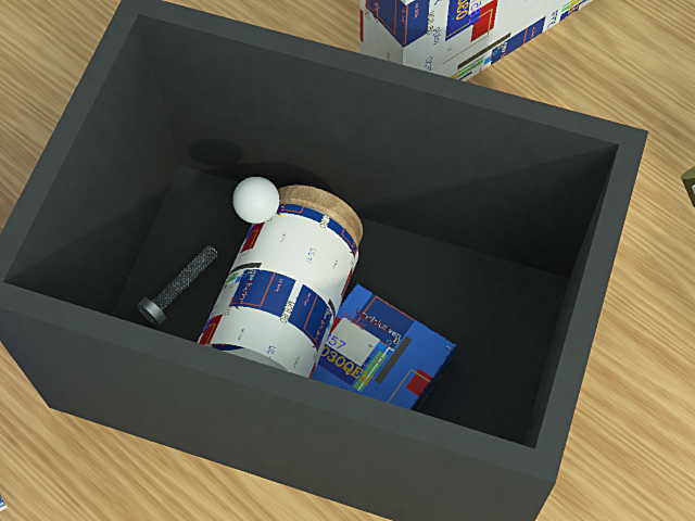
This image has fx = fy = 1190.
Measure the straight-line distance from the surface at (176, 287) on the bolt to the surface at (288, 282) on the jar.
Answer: I get 11 centimetres.
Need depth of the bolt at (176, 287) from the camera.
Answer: 76.2 centimetres from the camera.
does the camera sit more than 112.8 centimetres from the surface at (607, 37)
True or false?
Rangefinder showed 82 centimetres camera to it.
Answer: false
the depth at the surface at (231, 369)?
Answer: It's 54.5 centimetres away.
